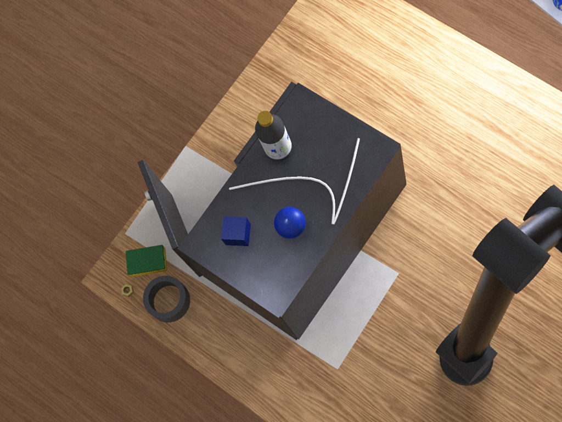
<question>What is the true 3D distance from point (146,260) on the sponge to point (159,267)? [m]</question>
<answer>0.04m.</answer>
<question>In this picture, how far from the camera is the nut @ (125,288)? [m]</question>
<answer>2.62m.</answer>
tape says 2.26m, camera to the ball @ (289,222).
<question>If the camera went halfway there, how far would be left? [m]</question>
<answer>1.13m.</answer>
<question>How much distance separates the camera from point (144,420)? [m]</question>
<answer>3.15m.</answer>
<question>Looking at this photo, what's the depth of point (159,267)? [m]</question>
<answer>2.59m.</answer>
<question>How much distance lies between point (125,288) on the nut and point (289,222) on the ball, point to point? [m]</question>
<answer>0.55m.</answer>
